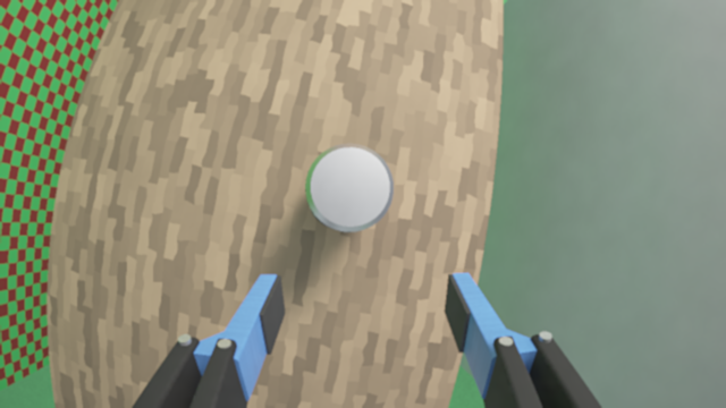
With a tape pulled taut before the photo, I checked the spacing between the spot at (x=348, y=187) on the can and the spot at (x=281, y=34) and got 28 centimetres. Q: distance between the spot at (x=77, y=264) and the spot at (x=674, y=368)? 95.6 centimetres
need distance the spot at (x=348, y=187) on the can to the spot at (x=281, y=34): 28 centimetres
